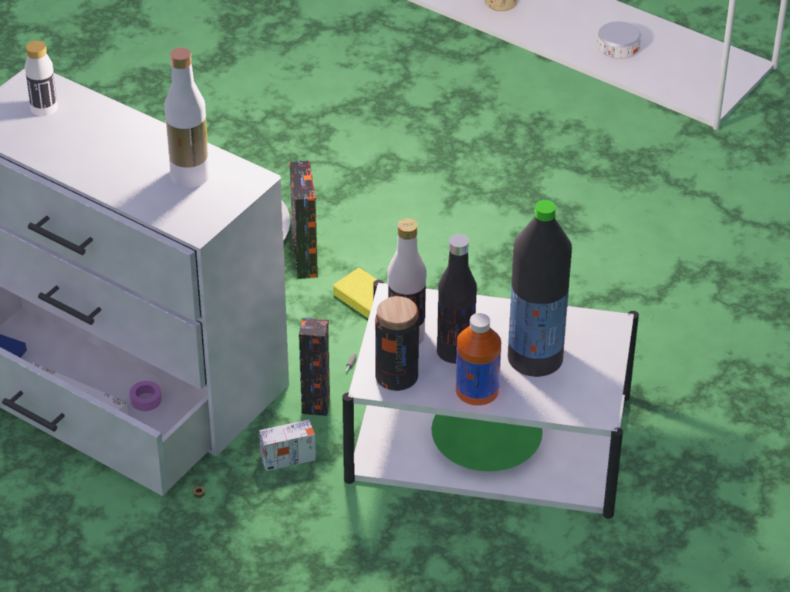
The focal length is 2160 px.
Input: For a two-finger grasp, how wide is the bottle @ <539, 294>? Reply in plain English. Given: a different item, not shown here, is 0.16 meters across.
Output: I'd estimate 0.09 meters.
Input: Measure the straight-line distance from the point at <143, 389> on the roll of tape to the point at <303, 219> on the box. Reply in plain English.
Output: roughly 0.41 meters
